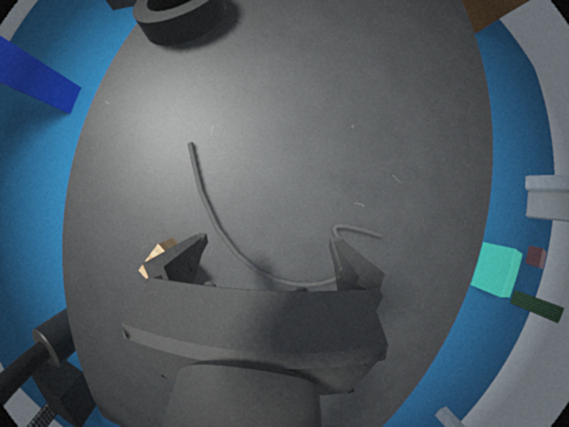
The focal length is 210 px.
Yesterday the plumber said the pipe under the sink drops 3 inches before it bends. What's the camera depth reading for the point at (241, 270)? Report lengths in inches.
8.1 inches.
